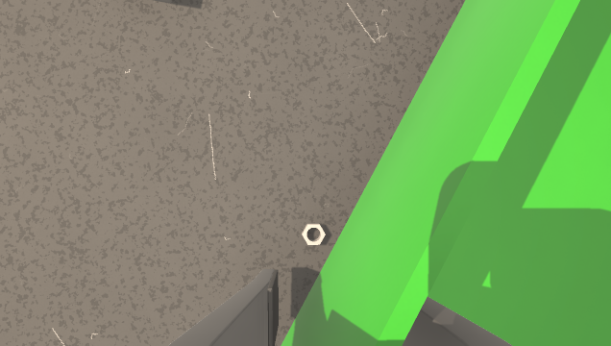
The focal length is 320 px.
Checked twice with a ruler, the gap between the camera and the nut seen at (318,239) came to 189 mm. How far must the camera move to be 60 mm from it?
129 mm
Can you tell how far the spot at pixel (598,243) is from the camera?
199 mm
